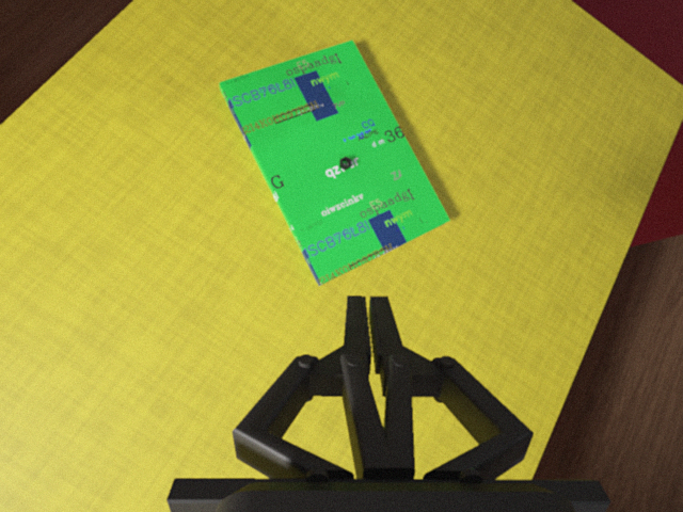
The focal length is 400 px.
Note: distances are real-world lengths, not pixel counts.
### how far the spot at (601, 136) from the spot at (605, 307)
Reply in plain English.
About 40.9 cm, straight-line.

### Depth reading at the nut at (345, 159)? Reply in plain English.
That's 34.4 cm.

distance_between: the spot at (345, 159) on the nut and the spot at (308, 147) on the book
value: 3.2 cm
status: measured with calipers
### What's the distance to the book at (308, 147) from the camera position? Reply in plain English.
It's 33.9 cm away.

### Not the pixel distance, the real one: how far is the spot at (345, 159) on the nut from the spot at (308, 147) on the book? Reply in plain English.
It comes to 3.2 cm.

